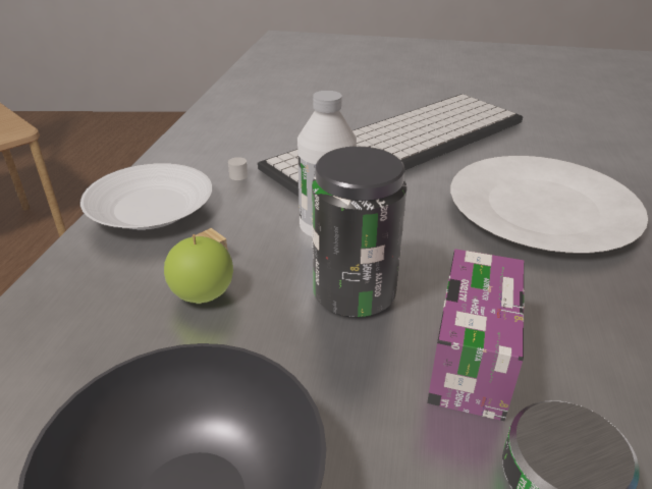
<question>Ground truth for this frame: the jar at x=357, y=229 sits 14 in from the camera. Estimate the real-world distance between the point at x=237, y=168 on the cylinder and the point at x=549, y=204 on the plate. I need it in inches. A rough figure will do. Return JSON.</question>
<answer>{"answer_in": 12}</answer>
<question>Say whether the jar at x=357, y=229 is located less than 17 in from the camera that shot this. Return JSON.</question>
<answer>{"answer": true}</answer>
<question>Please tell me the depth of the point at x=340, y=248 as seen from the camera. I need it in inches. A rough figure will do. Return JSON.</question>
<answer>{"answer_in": 14}</answer>
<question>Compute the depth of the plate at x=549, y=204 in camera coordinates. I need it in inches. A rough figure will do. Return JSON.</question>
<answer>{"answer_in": 21}</answer>
